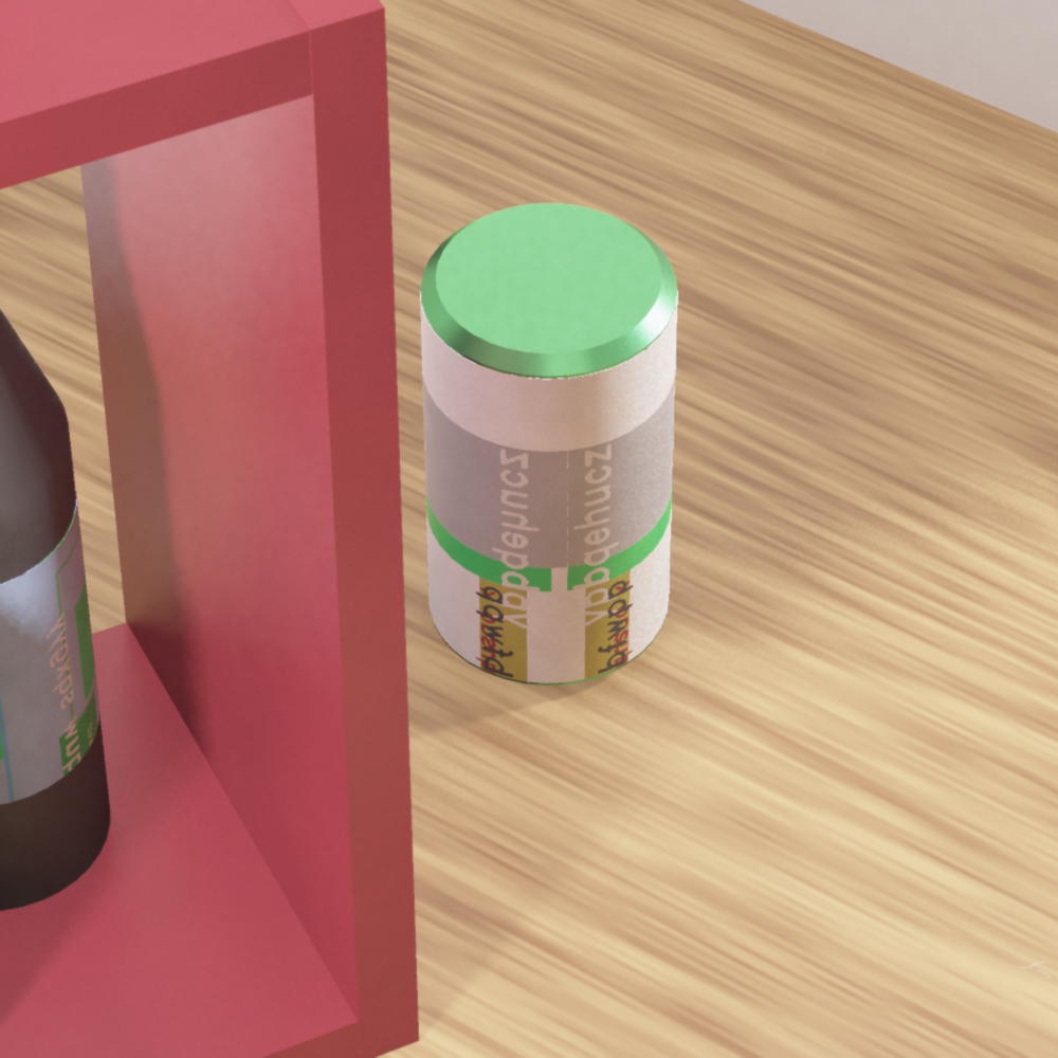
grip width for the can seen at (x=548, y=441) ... 65 millimetres
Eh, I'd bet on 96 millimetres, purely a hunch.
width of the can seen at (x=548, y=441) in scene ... 65 millimetres
